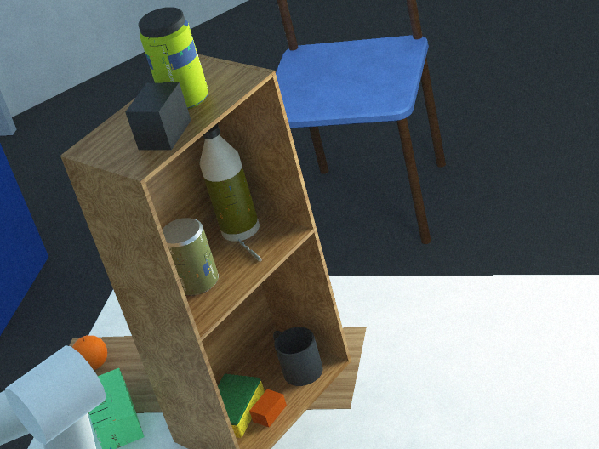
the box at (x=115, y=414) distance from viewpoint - 7.4 feet
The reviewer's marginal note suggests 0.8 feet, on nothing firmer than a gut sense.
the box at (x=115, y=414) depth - 7.4 feet
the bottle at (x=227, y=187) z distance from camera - 6.8 feet
